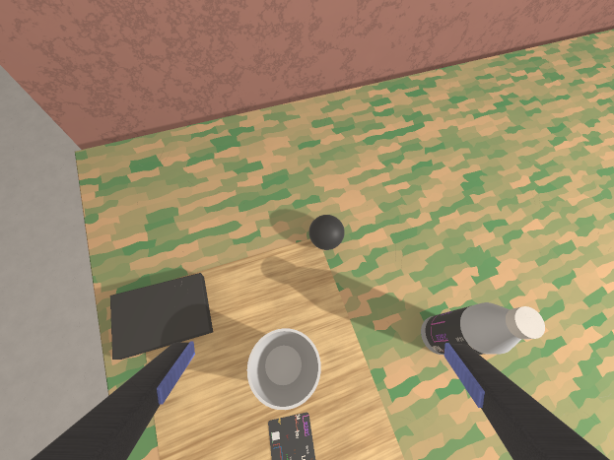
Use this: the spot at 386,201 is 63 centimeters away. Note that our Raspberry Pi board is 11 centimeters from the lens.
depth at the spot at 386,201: 63 centimeters
